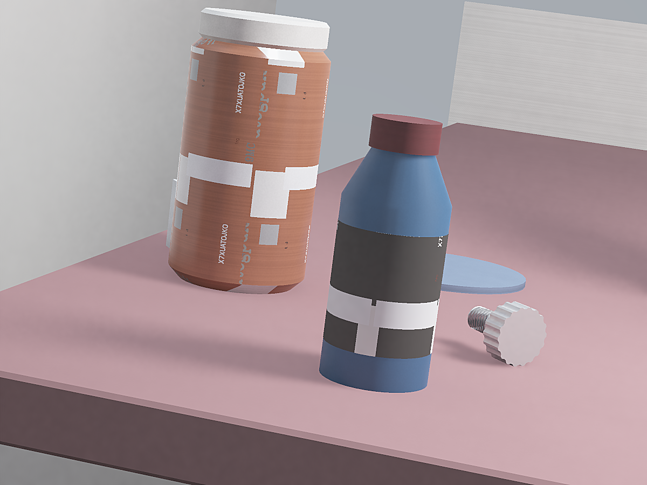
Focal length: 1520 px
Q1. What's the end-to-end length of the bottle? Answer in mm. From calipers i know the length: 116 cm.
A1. About 116 mm, going by the photo. Is 116 cm a typo?

